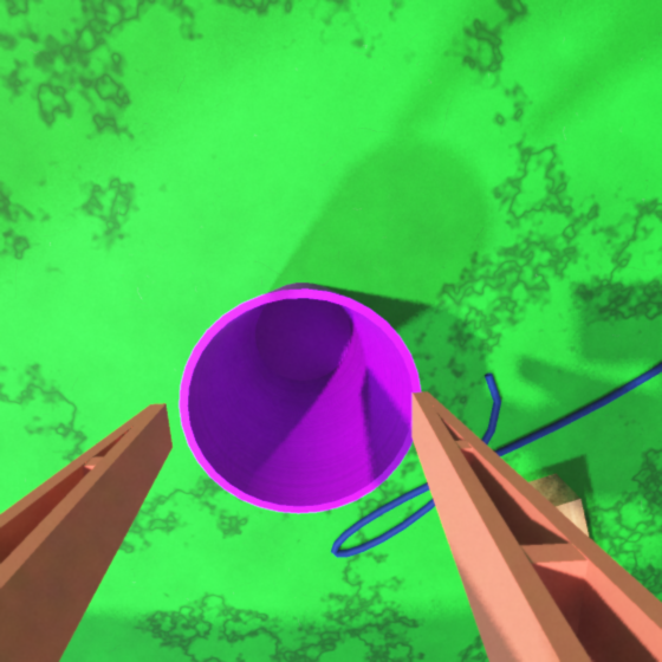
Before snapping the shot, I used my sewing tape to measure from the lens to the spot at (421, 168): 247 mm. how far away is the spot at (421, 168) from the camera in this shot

247 mm

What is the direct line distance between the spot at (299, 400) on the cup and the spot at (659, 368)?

Approx. 225 mm

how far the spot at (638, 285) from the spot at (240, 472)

Approx. 254 mm

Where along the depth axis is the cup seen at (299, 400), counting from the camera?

Approx. 248 mm

